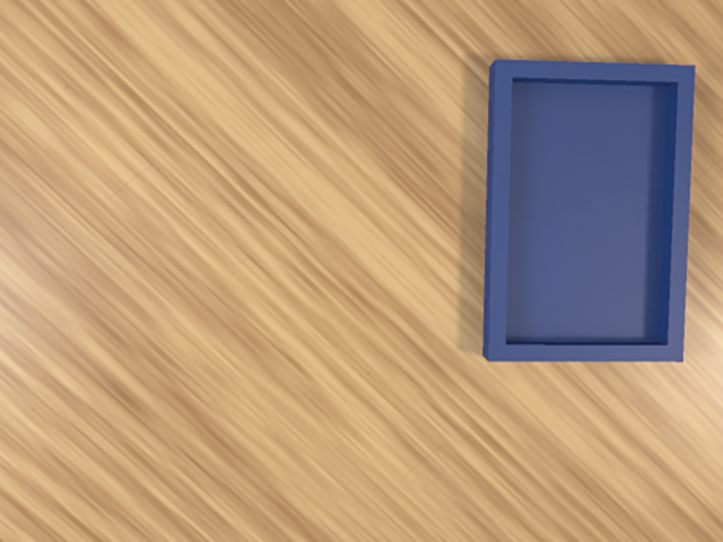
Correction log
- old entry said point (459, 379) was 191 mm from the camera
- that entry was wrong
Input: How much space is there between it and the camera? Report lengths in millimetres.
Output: 244 mm.
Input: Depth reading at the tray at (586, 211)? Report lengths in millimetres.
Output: 238 mm.
